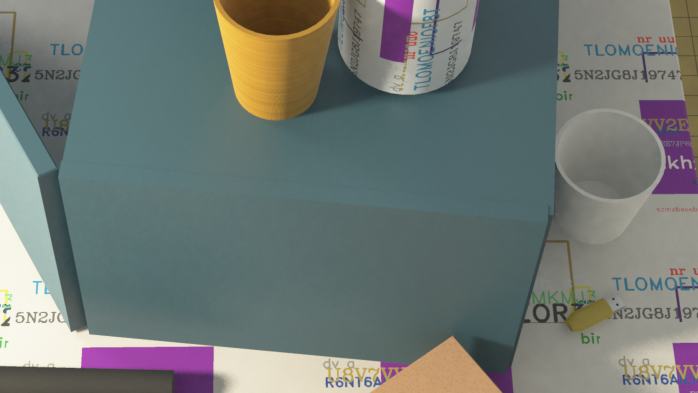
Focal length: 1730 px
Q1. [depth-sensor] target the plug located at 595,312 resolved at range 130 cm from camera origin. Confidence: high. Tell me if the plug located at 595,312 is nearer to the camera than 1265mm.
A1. No.

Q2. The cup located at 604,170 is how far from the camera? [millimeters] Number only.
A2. 1356

